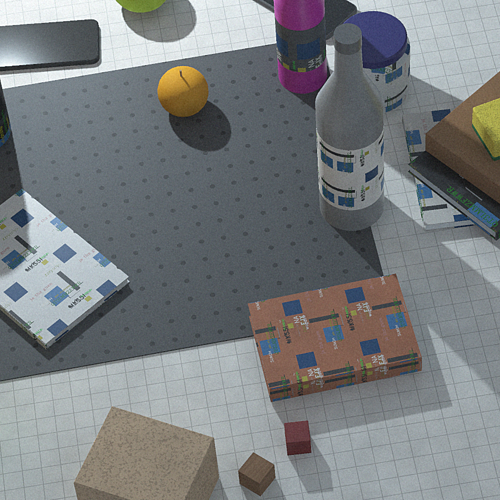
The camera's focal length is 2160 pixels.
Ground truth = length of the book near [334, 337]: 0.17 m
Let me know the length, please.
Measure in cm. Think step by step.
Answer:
True span = 17.0 cm (from the question)
No estimate is needed, so the answer is 17.0 cm.
